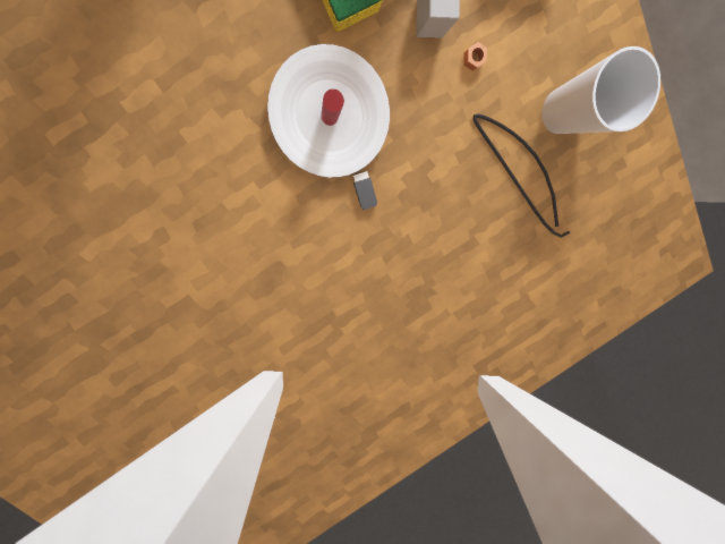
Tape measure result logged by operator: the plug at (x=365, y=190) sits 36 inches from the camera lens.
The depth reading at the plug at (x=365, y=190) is 36 inches.
